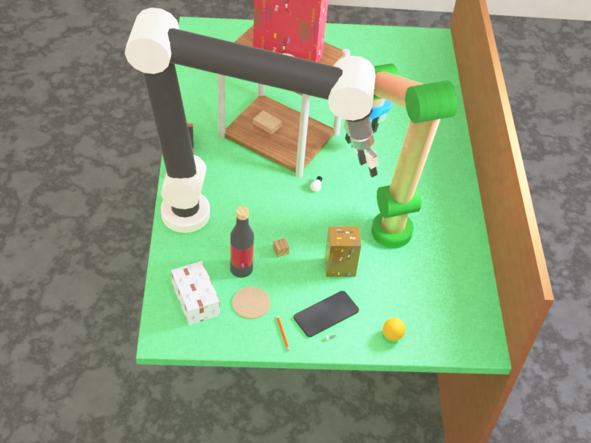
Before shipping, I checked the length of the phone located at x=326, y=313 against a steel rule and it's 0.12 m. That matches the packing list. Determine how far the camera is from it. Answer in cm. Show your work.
Actual size ≈ 12.0 cm (as stated)
Endpoints: (300, 327), (352, 300)
Size in pixels = √((352 − 300)² + (327 − 300)²) = 59 px
Focal length ≈ 910 px
Depth = focal length × actual size ÷ size in pixels = 910 × 12.0 ÷ 59 = 185.1 cm
